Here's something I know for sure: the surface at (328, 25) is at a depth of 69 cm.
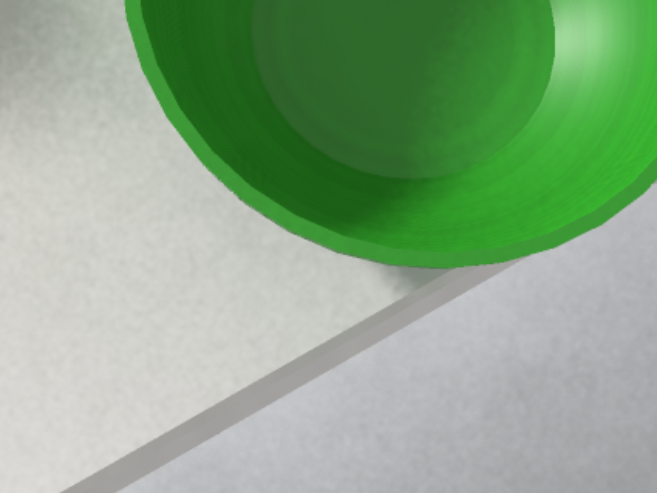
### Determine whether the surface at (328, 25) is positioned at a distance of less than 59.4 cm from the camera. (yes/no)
no

